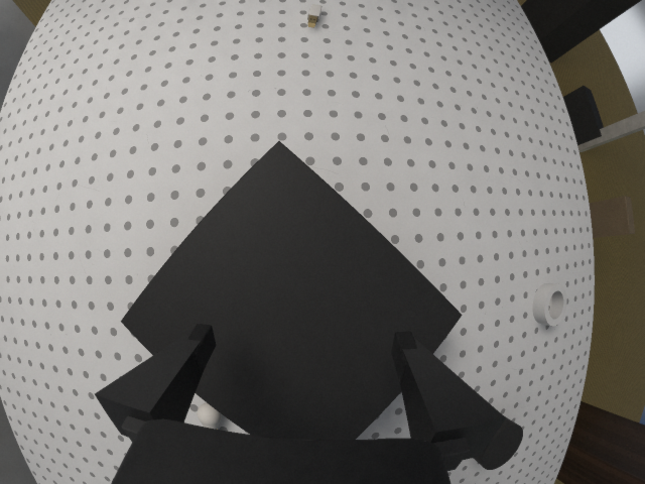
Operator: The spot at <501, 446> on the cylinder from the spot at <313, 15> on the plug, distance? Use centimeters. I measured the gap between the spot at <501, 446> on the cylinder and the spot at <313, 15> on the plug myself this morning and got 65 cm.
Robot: 65 cm.
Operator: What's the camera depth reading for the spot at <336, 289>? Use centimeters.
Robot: Roughly 22.1 cm.
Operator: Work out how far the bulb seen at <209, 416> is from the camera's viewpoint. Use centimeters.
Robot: Roughly 24.3 cm.
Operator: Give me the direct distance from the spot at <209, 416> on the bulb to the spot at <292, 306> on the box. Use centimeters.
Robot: Roughly 16.5 cm.
